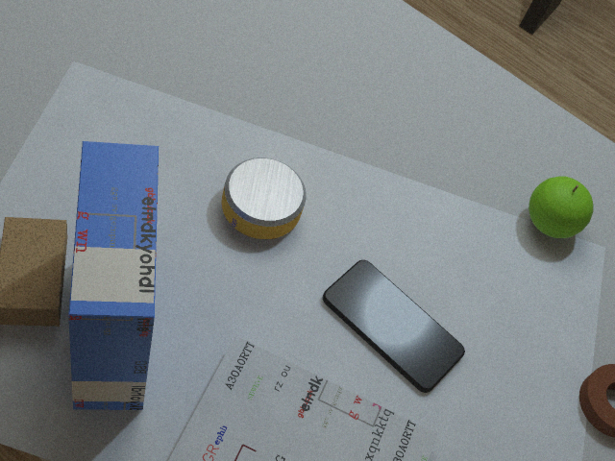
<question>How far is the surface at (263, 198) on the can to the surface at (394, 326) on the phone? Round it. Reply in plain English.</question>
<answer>Estimated: 18 centimetres.</answer>
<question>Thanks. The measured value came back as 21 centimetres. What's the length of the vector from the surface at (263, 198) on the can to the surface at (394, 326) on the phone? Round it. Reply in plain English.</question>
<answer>21 centimetres</answer>
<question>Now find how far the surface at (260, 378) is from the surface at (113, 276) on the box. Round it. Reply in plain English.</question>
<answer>Straight line: 25 centimetres.</answer>
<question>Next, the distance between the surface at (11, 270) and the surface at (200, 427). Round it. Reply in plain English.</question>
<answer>I get 26 centimetres.</answer>
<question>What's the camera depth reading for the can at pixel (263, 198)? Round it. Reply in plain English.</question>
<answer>The camera is 106 centimetres from the can at pixel (263, 198).</answer>
